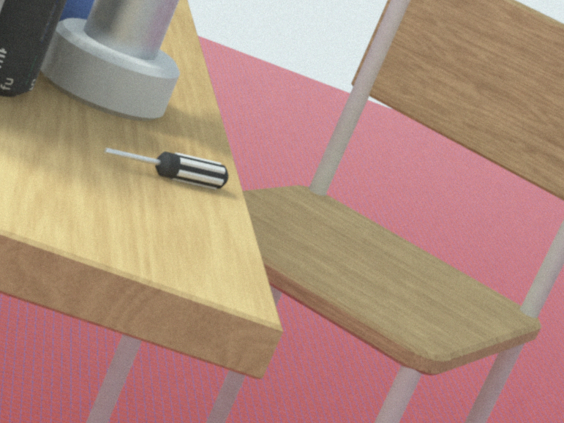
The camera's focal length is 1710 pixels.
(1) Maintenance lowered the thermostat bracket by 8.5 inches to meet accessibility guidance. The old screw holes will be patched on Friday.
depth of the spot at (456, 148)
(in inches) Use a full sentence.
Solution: The depth of the spot at (456, 148) is 223.5 inches.
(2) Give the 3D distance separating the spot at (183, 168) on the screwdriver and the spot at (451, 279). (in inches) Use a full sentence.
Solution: Measured point to point, the spot at (183, 168) on the screwdriver and the spot at (451, 279) are 61 inches apart.
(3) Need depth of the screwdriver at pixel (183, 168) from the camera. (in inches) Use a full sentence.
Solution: The screwdriver at pixel (183, 168) is at a depth of 37.6 inches.
